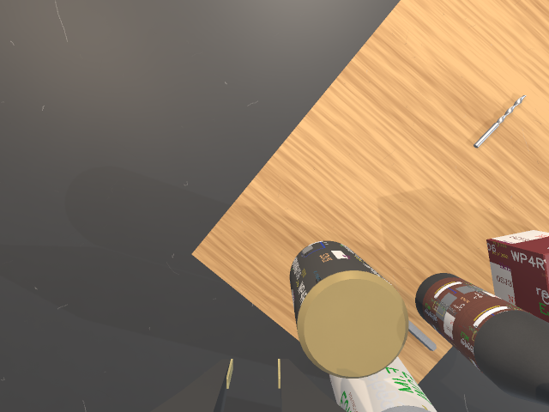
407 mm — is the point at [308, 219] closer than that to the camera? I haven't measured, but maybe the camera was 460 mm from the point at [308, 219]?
Yes.
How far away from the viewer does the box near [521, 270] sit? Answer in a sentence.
It's about 257 mm away.
